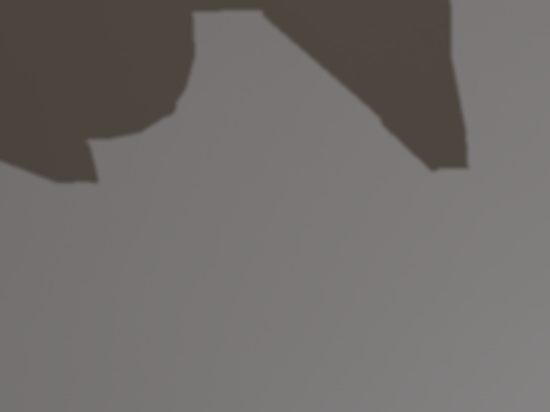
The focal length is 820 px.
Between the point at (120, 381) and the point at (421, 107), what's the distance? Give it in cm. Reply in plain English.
From the point at (120, 381) to the point at (421, 107) it is 9.4 cm.
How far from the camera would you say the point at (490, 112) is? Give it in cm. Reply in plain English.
The camera sees the point at (490, 112) at a depth of 16.7 cm.
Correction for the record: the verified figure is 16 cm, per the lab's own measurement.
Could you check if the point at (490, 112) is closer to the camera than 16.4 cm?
Yes.
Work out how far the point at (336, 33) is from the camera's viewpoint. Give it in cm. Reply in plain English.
Relative to the camera, the point at (336, 33) sits at a depth of 16 cm.
